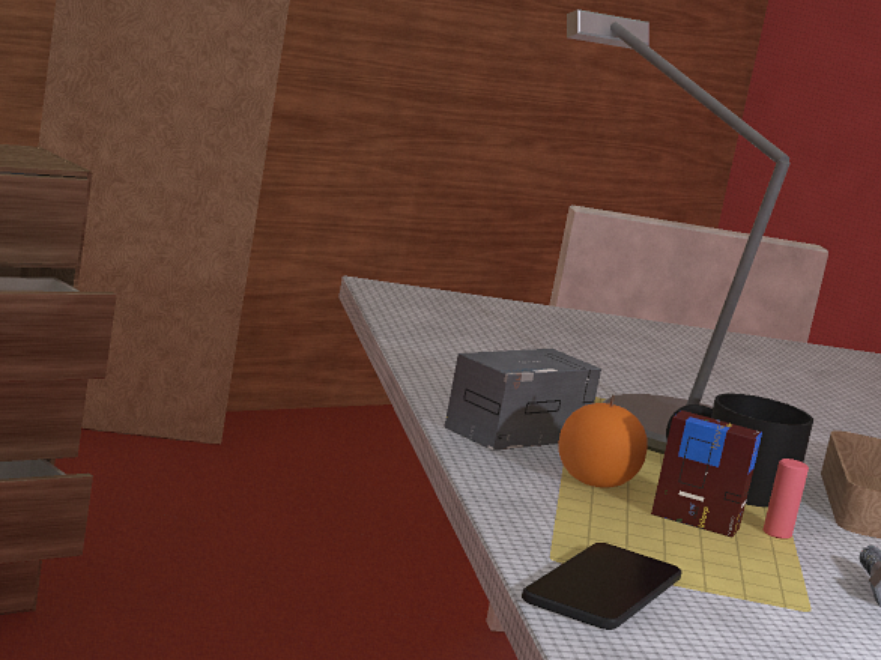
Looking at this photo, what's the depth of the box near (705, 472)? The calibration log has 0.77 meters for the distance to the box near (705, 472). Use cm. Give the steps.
Depth = 77.0 cm (given)
There's nothing to calculate: the depth is 77.0 cm.
